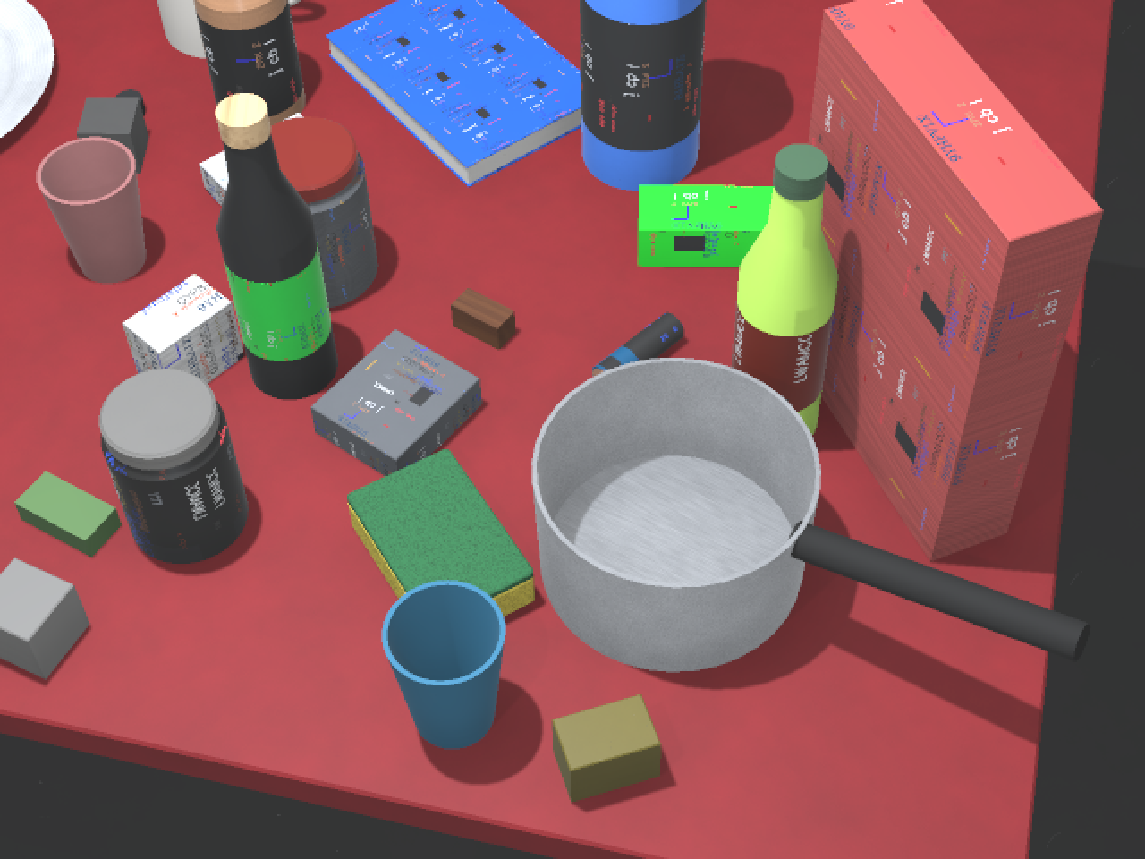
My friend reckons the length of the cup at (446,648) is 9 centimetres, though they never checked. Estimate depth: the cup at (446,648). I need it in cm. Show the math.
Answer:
True size: about 9.7 cm
Edges: (429, 741), (450, 581)
Size in the image = sqrt((450 - 429)^2 + (741 - 581)^2) = 161 px
Focal length: about 1800 px
Depth = focal length * true size / size in the image = 1800 * 9.7 / 161 = 108.4 cm
